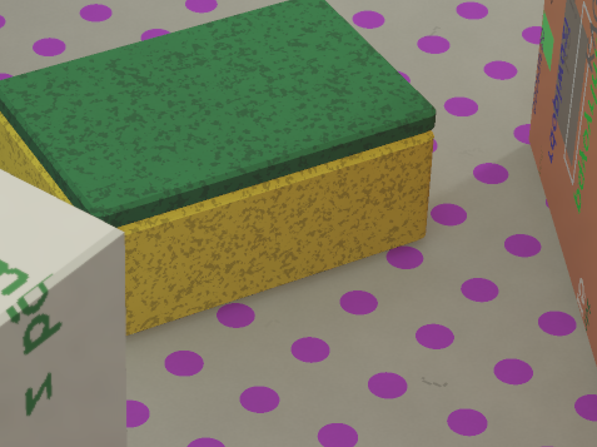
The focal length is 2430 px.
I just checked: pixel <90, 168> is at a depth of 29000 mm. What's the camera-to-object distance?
Roughly 544 mm. The 29000 mm figure must have the wrong number or unit.
